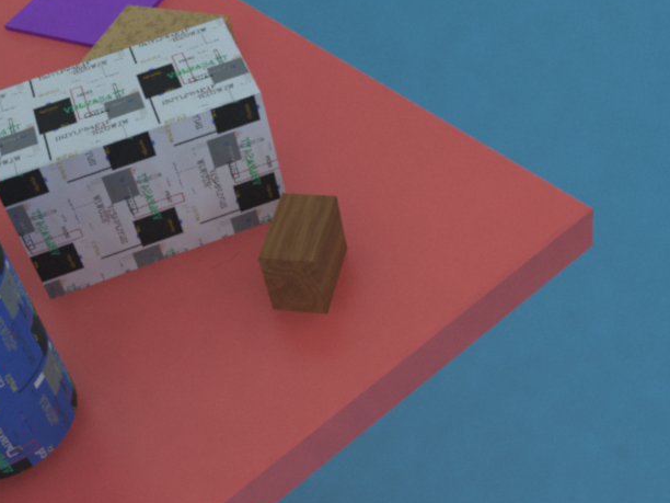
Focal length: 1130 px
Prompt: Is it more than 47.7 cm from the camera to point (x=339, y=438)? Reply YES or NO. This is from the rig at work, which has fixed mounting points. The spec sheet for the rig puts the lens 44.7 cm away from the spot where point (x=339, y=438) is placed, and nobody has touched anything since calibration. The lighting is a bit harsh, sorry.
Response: NO

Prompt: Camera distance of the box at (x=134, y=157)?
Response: 46.4 cm

